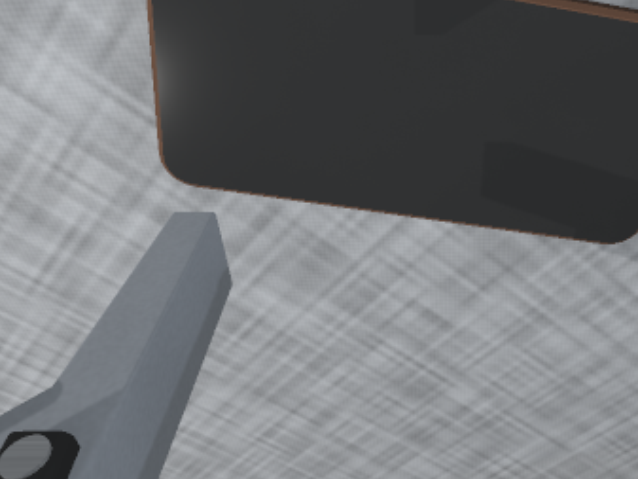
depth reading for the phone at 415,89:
149 millimetres
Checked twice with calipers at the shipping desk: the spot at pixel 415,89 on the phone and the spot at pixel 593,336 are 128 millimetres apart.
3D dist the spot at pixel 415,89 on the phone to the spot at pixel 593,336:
128 millimetres
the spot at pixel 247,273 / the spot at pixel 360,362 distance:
61 millimetres
